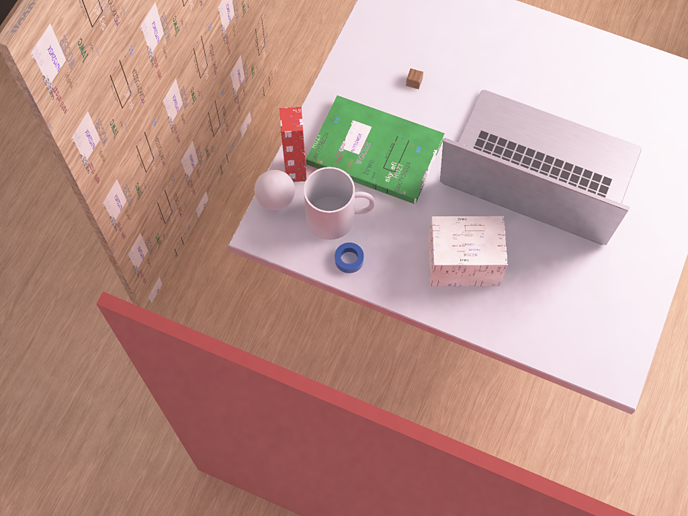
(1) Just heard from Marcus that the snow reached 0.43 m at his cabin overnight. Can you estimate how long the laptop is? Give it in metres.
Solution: Approx. 0.33 m.
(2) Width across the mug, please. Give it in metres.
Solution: Approx. 0.12 m.
